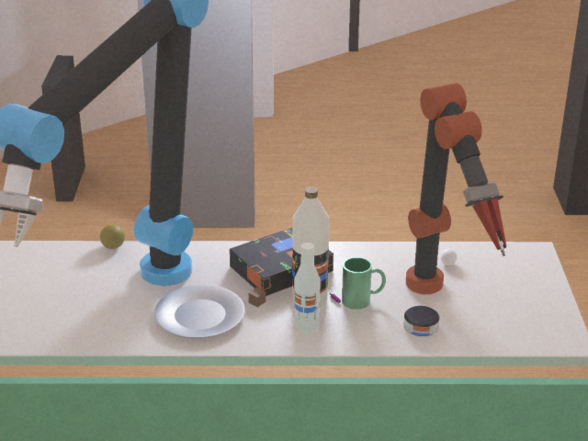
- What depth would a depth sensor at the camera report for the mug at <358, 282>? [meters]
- Approximately 2.58 m
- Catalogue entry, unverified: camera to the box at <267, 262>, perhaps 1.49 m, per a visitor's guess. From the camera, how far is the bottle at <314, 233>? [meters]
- Approximately 2.51 m
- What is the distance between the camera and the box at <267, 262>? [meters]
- Approximately 2.69 m
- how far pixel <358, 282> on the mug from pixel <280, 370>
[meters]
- Approximately 0.94 m
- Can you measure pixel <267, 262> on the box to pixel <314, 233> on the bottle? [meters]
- Approximately 0.23 m
